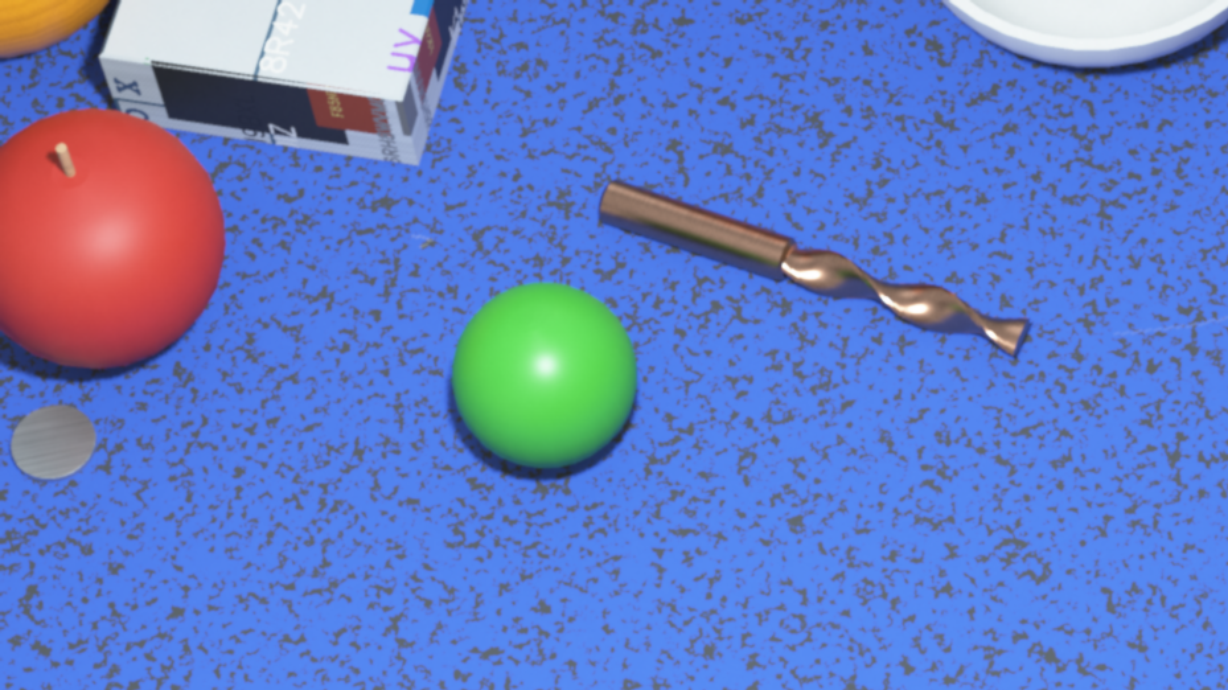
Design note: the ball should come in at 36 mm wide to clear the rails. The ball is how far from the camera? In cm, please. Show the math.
Actual size ≈ 4.2 cm
Edge pixels: (452, 374), (636, 374)
Size in the image = 636 − 452 = 184 px
Focal length ≈ 4870 px
Depth = focal length × actual size / size in the image = 4870 × 4.2 / 184 = 111.2 cm
